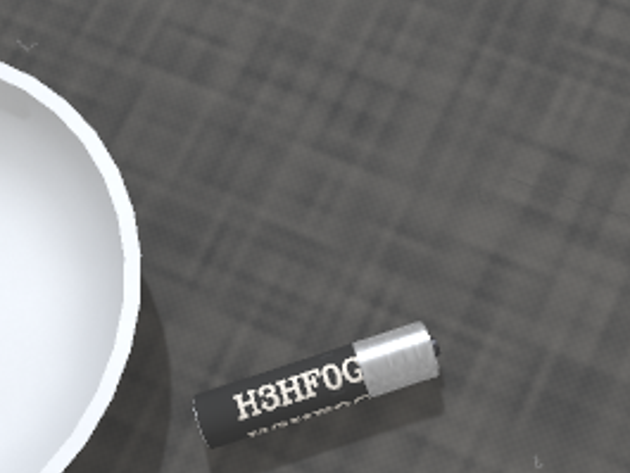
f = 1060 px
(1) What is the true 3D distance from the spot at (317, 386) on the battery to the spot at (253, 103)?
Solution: About 6.4 cm
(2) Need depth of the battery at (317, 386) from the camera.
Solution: About 18.6 cm
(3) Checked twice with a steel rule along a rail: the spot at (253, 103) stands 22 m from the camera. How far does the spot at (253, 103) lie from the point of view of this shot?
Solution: 22 m can't be right. It looks like about 21.9 cm.
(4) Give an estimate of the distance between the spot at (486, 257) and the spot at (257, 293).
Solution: About 4.4 cm
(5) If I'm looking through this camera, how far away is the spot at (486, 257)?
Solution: About 20.1 cm
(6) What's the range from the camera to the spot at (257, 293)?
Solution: About 20.4 cm
